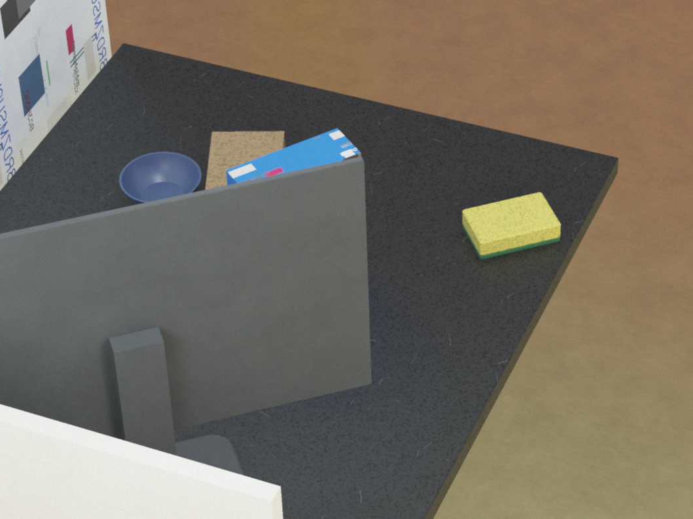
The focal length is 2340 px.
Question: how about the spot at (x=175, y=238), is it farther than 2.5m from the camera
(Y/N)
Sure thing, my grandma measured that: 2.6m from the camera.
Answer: Y.

